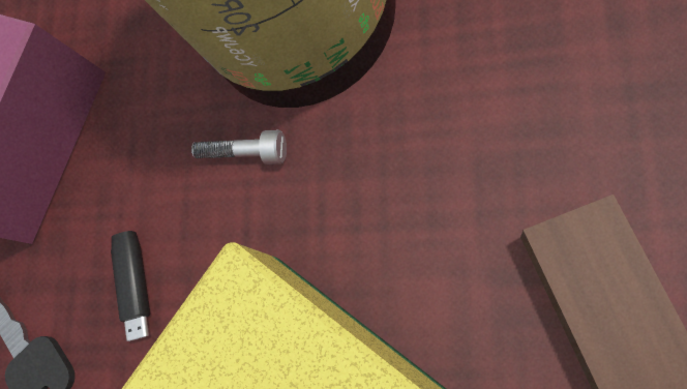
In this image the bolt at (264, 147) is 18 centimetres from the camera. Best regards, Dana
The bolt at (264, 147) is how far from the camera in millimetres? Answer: 180 mm
